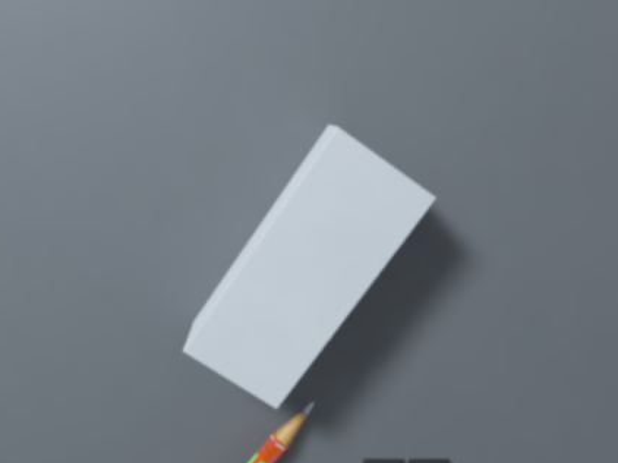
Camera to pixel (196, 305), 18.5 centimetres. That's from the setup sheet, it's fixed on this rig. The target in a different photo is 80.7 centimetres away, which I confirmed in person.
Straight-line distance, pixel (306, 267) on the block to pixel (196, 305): 4.6 centimetres.
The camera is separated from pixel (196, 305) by 18.5 centimetres.
